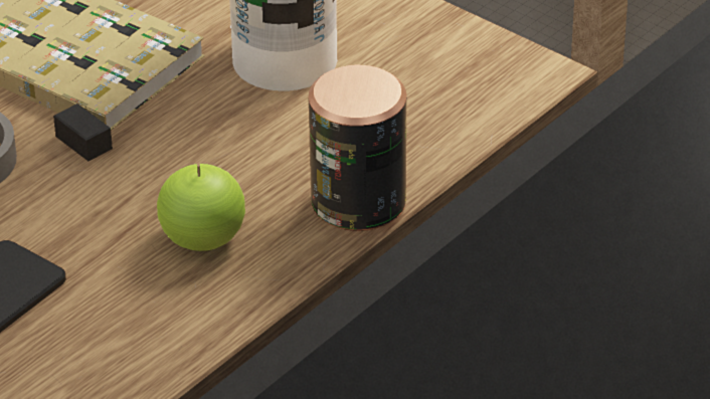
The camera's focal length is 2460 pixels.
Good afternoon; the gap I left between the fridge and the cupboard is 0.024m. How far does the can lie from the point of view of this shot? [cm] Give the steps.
Actual size ≈ 12.6 cm
Edges: (357, 65), (357, 230)
Apparent size = 230 − 65 = 165 px
Depth = focal length × actual size / apparent size = 2460 × 12.6 / 165 = 187.9 cm
